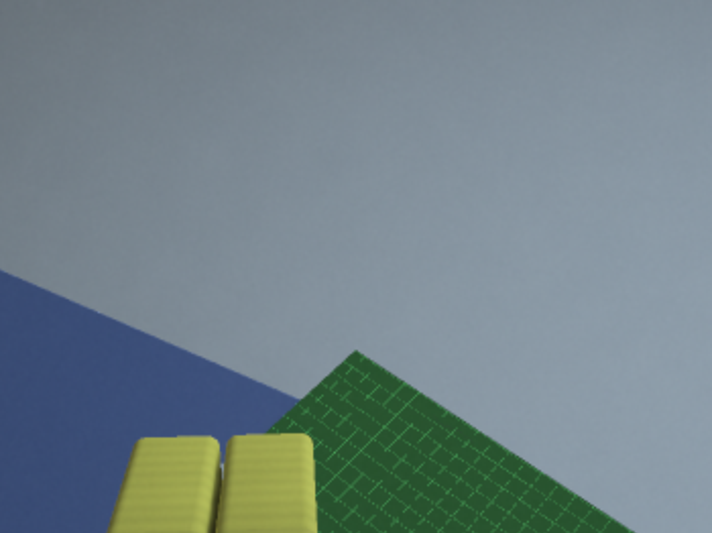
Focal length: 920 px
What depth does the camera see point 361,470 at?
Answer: 46cm
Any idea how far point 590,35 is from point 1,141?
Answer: 127cm
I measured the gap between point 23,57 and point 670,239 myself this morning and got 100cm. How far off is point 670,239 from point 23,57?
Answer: 100cm
